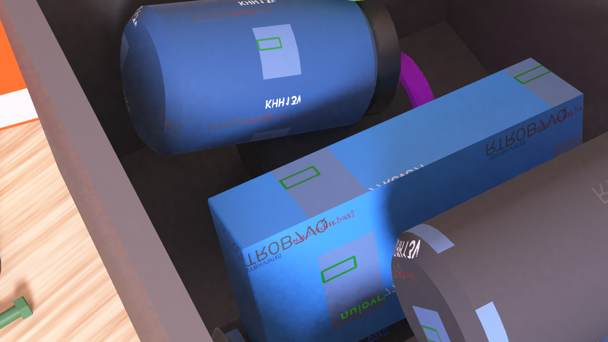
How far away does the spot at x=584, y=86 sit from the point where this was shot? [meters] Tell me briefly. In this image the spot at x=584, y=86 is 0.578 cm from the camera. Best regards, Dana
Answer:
0.578 cm can't be right. It looks like about 0.578 metres.
